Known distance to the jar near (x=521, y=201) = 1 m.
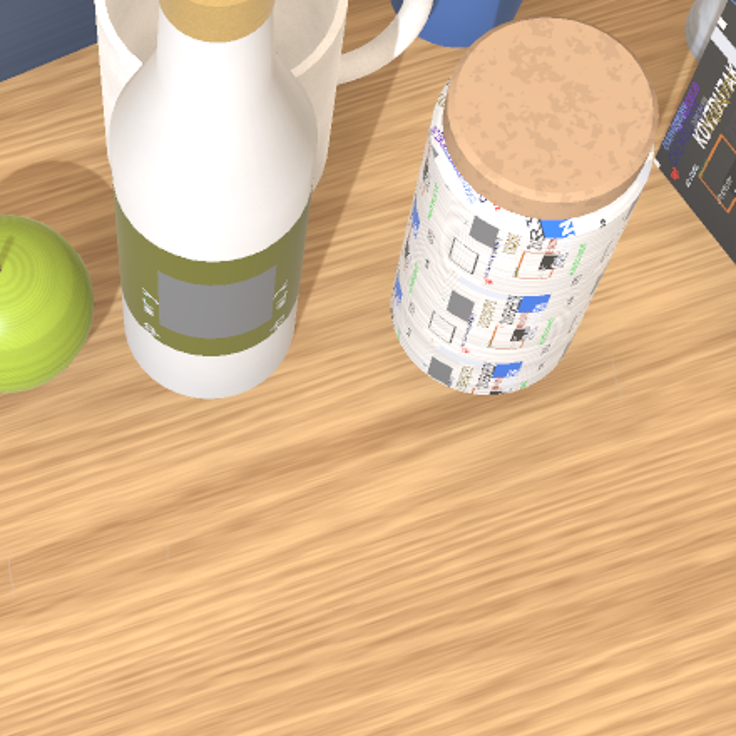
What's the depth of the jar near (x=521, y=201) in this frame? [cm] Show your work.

Distance from the camera = 100.0 cm, as given
There's nothing to calculate: the depth is 100.0 cm.
